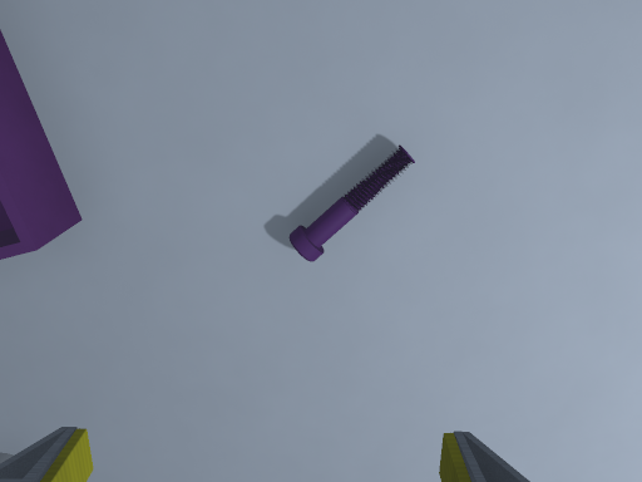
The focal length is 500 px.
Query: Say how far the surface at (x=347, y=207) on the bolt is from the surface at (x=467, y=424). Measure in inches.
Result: 8.5 in
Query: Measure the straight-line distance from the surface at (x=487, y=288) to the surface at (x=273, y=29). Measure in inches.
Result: 9.1 in
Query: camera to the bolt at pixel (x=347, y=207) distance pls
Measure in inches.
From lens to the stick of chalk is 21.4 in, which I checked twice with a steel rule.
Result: 12.6 in
